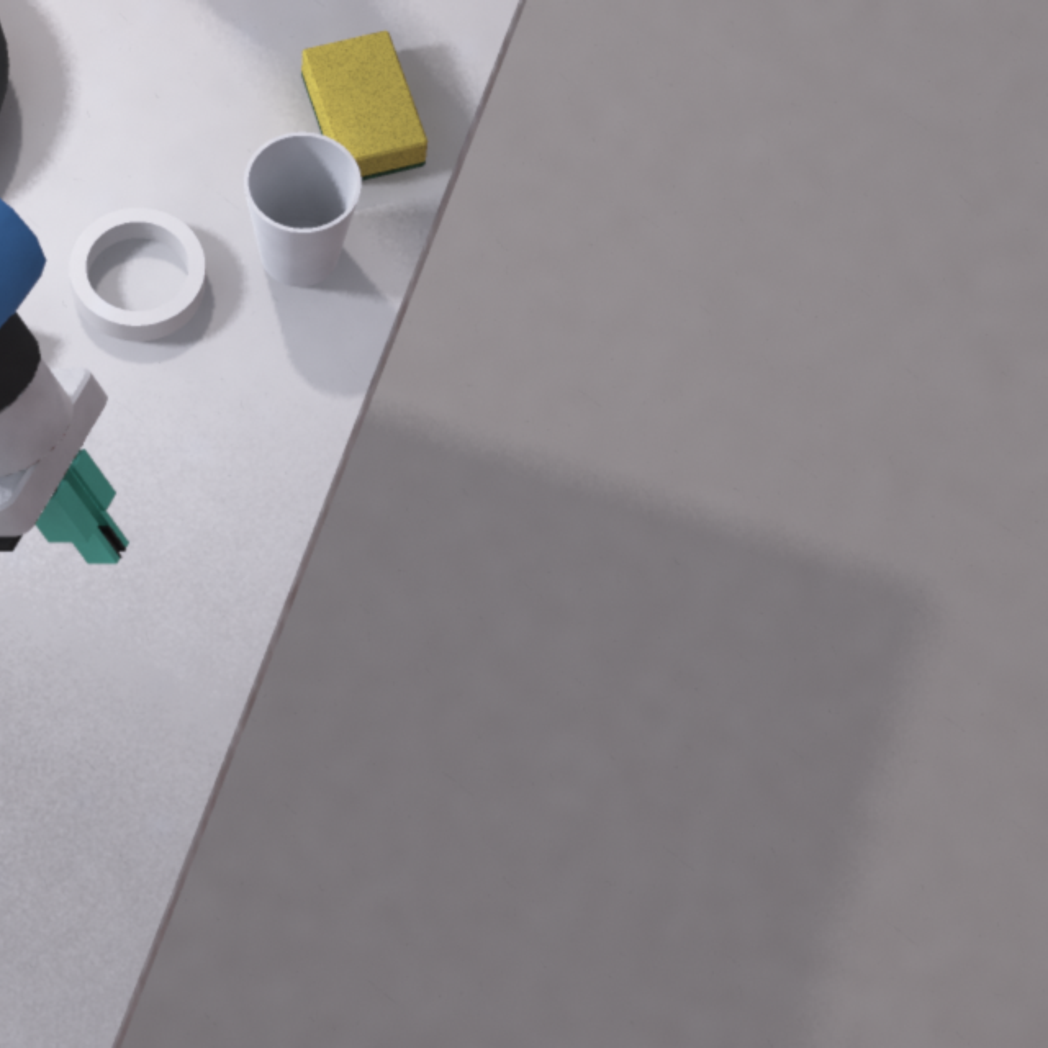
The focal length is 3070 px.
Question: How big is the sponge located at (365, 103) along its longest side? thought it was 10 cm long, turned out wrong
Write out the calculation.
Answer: Depth ≈ 231.6 cm
Opposite edges: (342, 42), (386, 174)
Size in the image = √((386 − 342)² + (174 − 42)²) = 139 px
Actual size = depth × size in the image / focal length = 231.6 × 139 / 3070 = 10.5 cm
